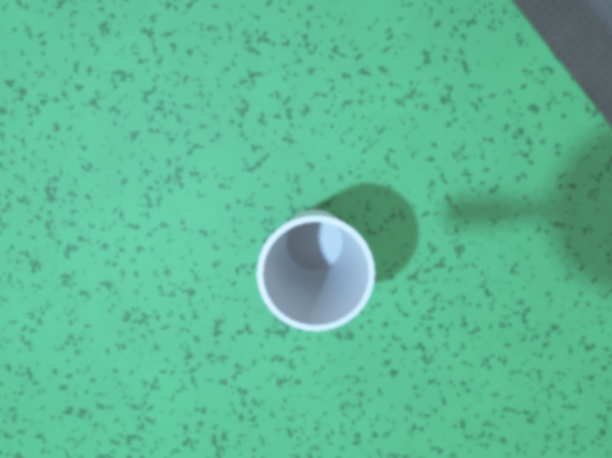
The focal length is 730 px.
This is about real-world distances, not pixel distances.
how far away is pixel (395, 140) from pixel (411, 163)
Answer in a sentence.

My estimate is 20 millimeters.

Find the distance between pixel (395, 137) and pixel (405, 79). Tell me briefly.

Somewhere around 40 millimeters.

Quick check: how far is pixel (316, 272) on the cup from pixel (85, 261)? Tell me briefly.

Approximately 164 millimeters.

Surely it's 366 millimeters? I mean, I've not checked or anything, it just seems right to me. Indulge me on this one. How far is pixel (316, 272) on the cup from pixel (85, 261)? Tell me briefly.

About 164 millimeters apart.

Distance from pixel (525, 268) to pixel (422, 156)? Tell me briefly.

About 110 millimeters, straight-line.

